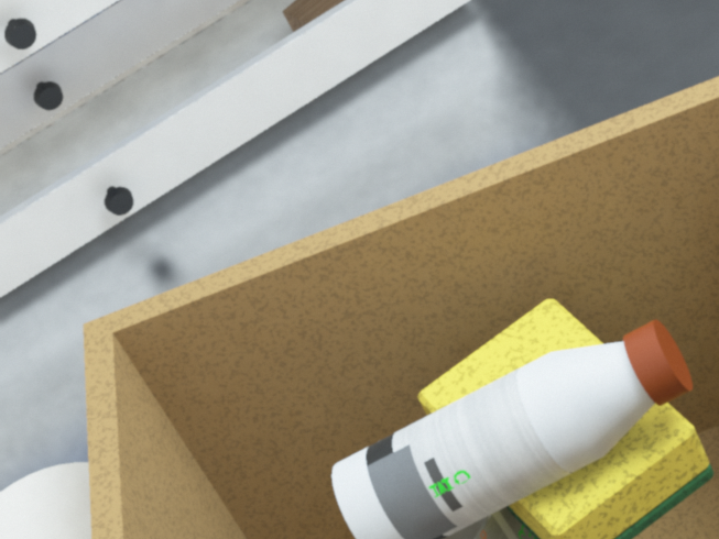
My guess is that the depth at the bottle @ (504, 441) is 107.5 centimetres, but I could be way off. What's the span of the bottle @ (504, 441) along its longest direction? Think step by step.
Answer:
Distance ≈ 111.0 cm
Edge pixels: (347, 521), (680, 352)
Size in pixels = √((680 − 347)² + (521 − 352)²) = 373 px
Focal length ≈ 2960 px
Actual size = distance × size in pixels ÷ focal length = 111.0 × 373 ÷ 2960 = 14.0 cm
